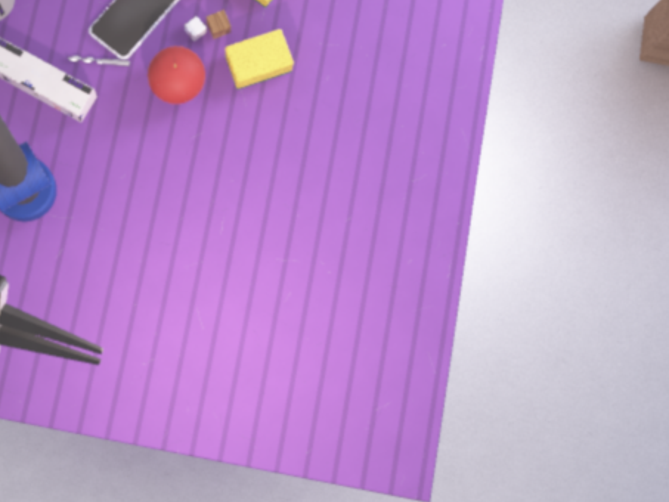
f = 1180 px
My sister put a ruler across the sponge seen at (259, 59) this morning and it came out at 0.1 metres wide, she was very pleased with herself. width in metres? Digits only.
0.1
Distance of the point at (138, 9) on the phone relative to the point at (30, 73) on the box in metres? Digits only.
0.22
